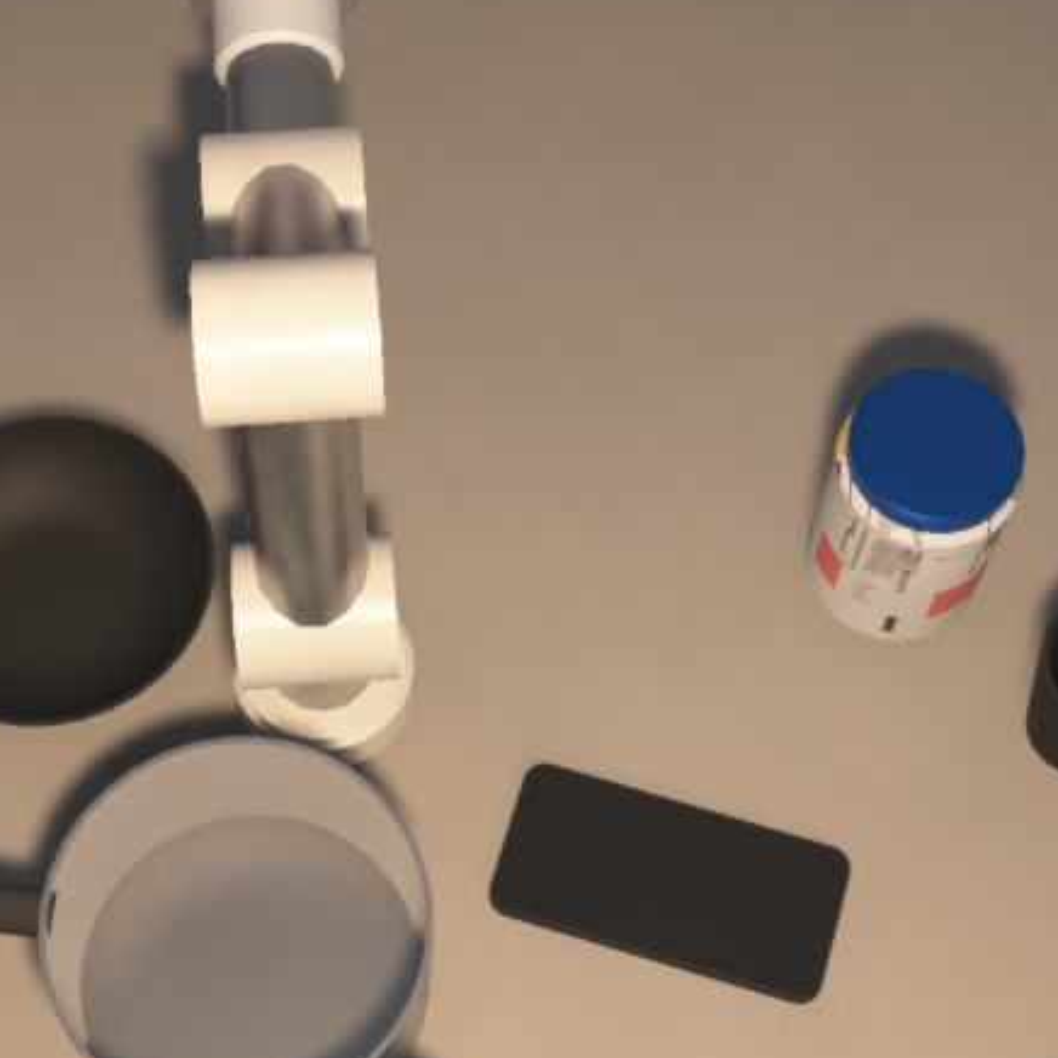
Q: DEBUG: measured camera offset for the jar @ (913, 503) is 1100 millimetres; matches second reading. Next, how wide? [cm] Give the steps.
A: Distance = 110.0 cm (given)
Edges: (830, 465), (995, 541)
Size in pixels = √((995 − 830)² + (541 − 465)²) = 182 px
Focal length ≈ 2440 px
Real size = distance × size in pixels / focal length = 110.0 × 182 / 2440 = 8.2 cm
